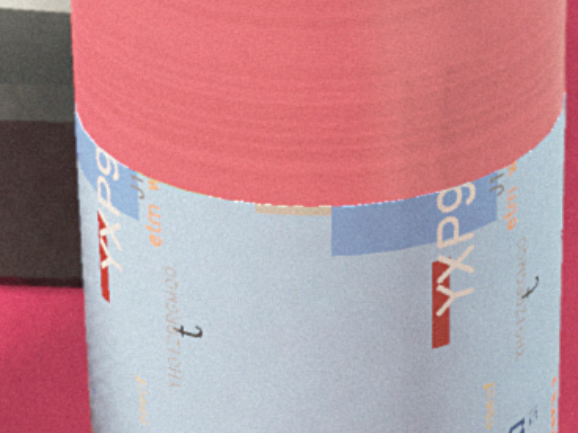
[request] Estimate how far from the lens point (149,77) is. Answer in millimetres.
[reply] 384
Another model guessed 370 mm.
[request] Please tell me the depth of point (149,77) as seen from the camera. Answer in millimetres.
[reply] 384
